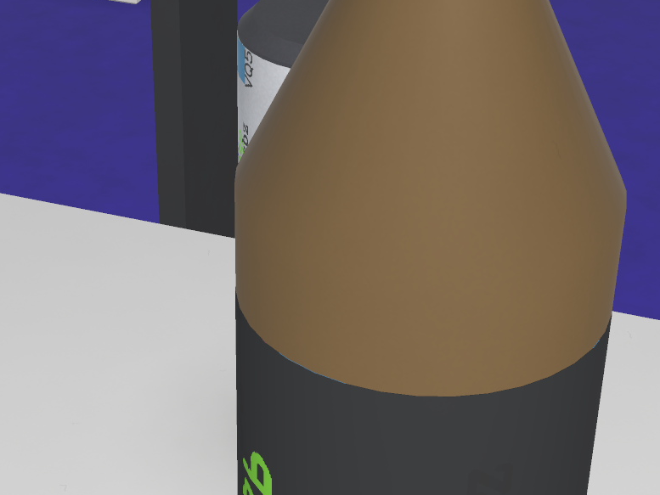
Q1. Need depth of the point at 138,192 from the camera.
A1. ~2177 mm

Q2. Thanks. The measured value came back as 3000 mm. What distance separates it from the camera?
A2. 3000 mm

